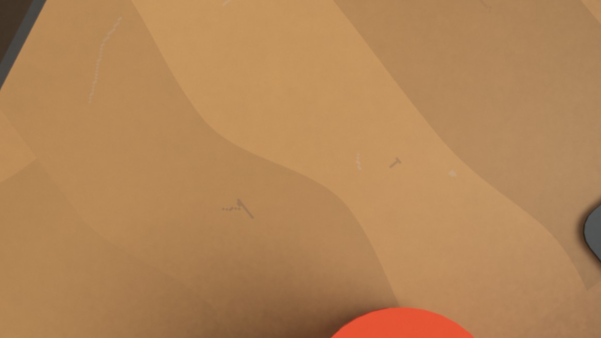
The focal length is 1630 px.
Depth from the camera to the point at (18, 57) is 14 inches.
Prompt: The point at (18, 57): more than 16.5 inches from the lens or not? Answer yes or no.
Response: no

